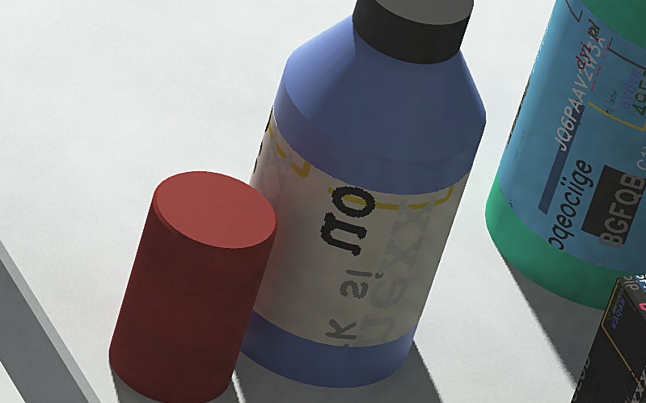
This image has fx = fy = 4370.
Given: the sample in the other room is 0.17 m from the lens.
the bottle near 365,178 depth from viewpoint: 1.156 m
